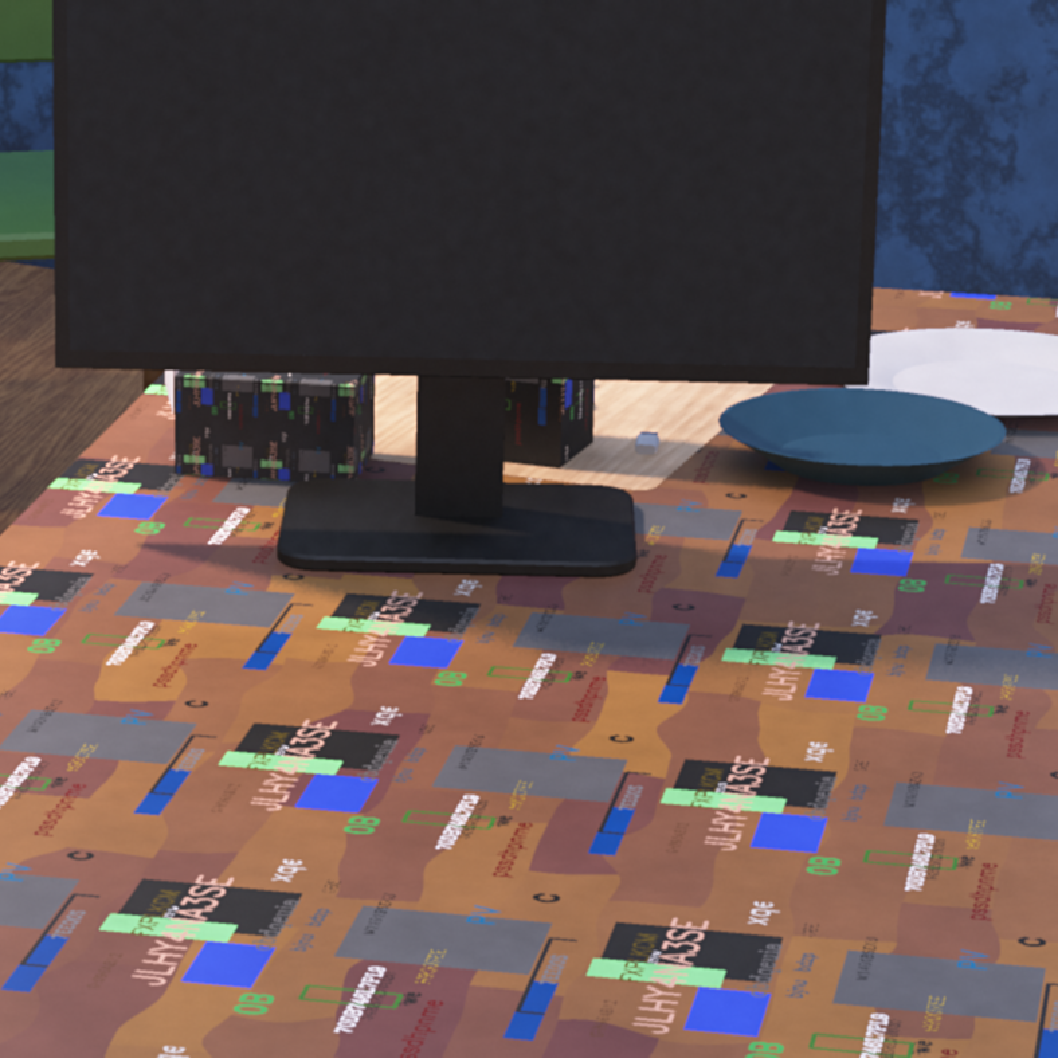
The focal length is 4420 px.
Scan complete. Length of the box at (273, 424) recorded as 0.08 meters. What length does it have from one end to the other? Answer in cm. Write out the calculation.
True size ~ 8.0 cm (given)
So the length is 8.0 cm.
